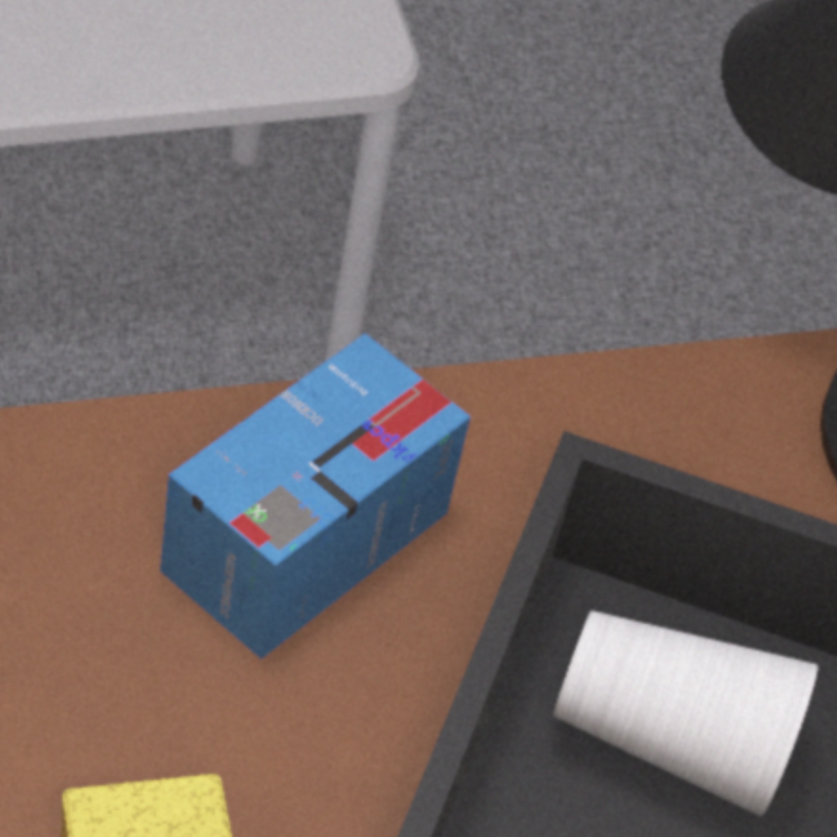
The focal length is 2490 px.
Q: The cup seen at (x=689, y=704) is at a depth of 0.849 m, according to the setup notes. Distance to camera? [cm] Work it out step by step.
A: Distance ≈ 84.9 cm (as stated)
No estimate is needed, so the answer is 84.9 cm.
